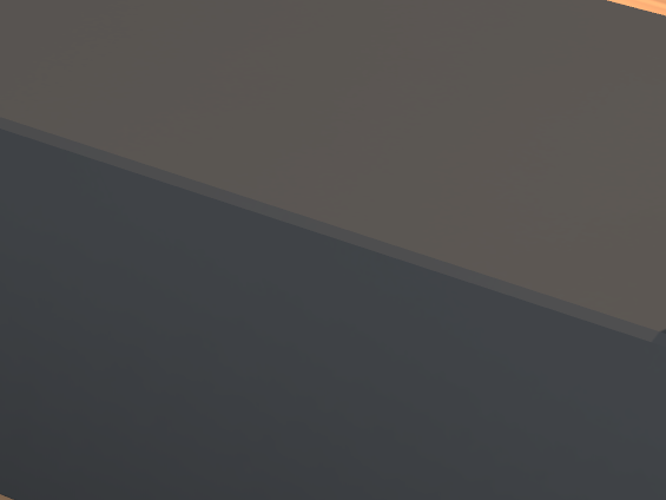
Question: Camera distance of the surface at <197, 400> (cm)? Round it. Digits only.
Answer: 28

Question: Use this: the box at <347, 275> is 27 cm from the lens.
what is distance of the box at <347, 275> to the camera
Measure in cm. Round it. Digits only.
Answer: 27

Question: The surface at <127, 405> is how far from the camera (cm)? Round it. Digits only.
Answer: 29

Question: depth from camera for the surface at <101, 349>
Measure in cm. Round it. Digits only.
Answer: 29

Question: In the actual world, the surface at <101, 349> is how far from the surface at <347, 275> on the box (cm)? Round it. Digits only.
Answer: 3

